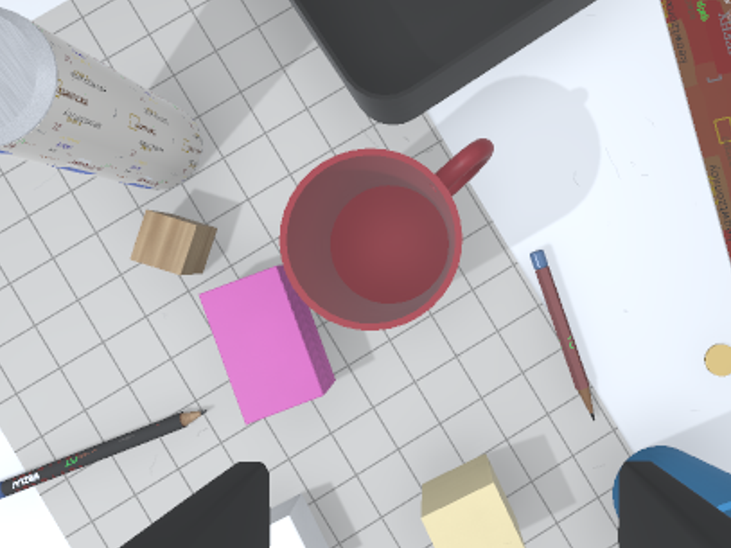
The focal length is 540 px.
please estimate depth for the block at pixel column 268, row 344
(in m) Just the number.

0.304

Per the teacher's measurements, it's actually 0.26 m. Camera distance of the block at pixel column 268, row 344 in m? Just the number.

0.26

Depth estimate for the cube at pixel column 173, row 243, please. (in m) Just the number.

0.271

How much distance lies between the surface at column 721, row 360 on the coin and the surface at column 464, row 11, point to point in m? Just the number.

0.229

